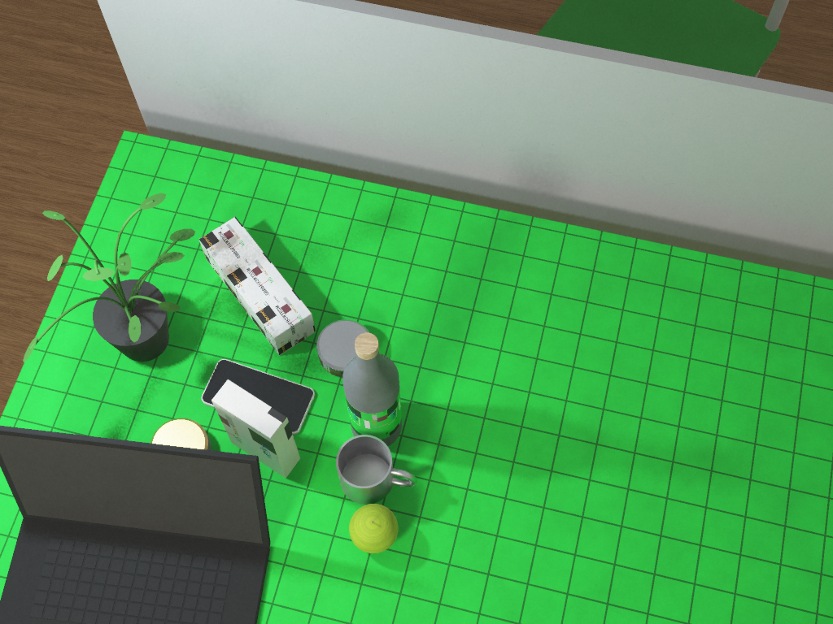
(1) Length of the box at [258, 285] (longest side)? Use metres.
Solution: ~0.22 m
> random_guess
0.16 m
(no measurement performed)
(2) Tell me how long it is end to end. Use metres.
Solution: ~0.22 m
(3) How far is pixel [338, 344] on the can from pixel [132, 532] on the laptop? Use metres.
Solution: ~0.4 m
